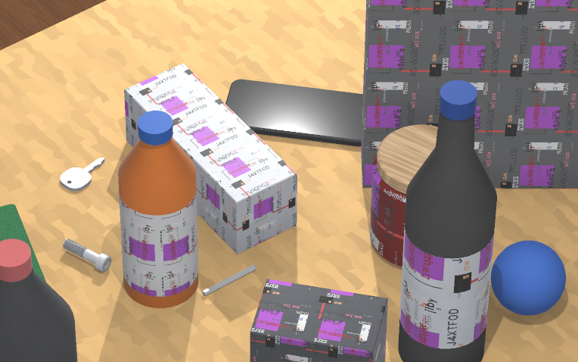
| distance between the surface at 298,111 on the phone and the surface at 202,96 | 0.1 m |
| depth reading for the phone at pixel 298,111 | 2.6 m |
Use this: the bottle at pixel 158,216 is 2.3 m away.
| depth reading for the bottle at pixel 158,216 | 2.3 m |
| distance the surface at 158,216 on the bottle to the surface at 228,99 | 0.3 m |
